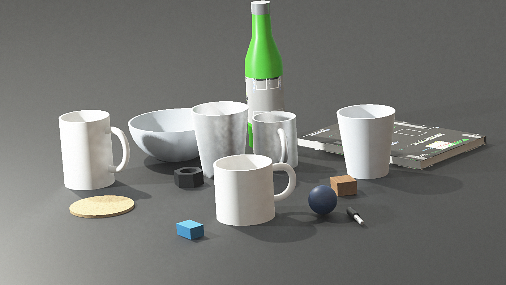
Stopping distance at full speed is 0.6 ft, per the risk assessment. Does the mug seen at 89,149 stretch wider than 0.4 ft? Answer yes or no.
No.
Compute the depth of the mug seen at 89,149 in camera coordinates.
About 7.1 ft.
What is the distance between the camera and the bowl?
About 7.4 ft.
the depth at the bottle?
About 7.6 ft.
